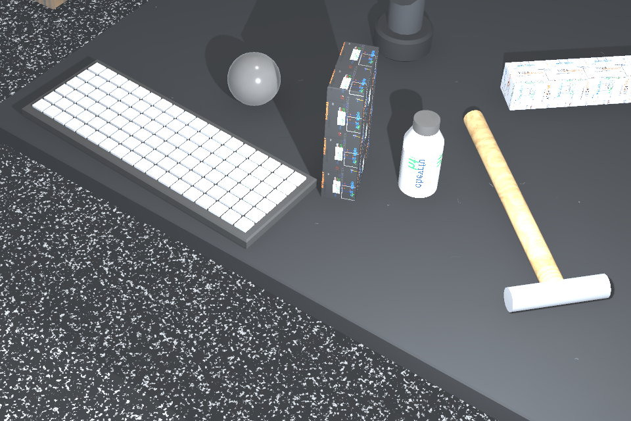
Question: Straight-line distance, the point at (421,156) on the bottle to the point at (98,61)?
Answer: 0.46 m

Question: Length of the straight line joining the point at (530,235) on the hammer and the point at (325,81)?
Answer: 0.37 m

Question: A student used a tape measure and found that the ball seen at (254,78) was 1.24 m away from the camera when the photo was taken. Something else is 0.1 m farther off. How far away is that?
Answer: 1.34 m

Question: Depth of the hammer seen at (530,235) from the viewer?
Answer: 1.12 m

